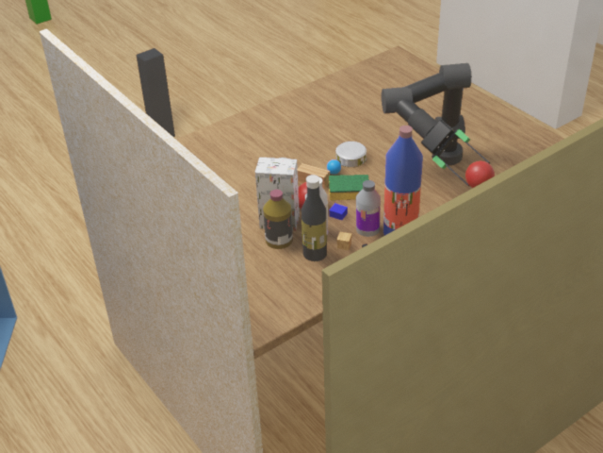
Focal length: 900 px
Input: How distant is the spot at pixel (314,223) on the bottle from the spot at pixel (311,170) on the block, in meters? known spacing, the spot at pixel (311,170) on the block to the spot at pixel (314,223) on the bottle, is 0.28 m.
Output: 0.28 m
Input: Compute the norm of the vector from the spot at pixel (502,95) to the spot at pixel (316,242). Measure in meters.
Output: 1.76 m
